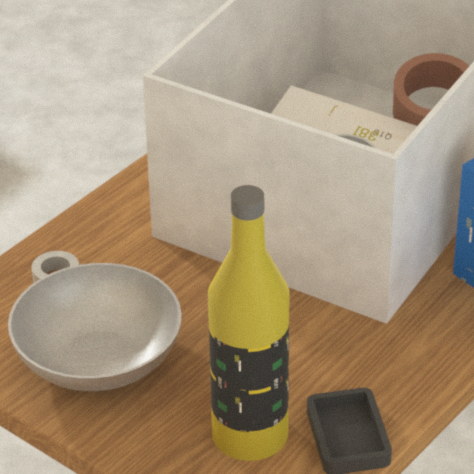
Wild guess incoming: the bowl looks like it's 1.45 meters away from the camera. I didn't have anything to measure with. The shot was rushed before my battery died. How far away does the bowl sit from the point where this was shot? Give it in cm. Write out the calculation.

Physical size ≈ 17.6 cm
Edge pixels: (8, 327), (179, 327)
Size in the image = 179 - 8 = 171 px
Focal length ≈ 1710 px
Distance from the camera = focal length * physical size / size in the image = 1710 * 17.6 / 171 = 176.0 cm
